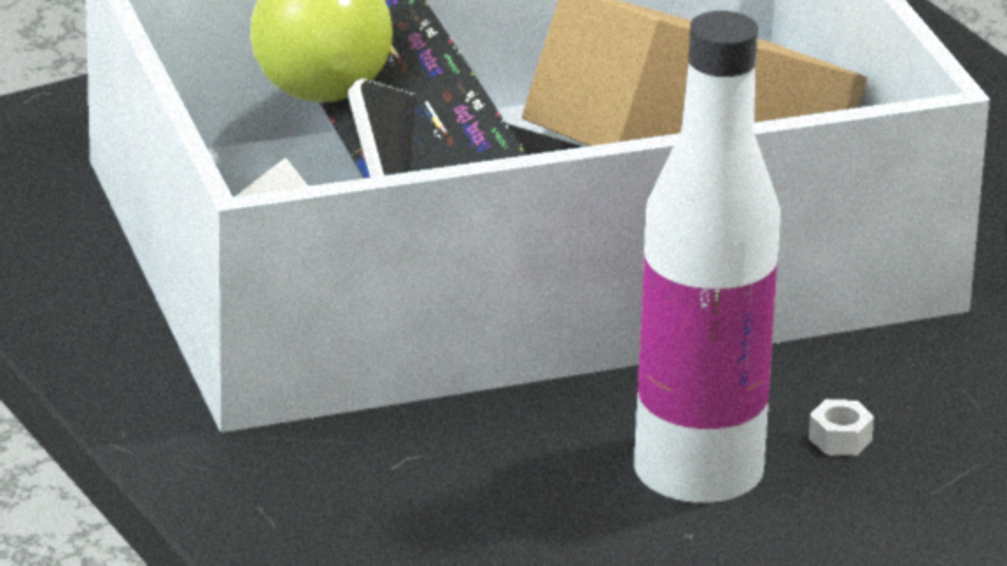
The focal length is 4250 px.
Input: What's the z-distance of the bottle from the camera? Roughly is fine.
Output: 1.9 meters.
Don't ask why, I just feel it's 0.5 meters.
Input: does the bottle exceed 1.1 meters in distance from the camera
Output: Yes.
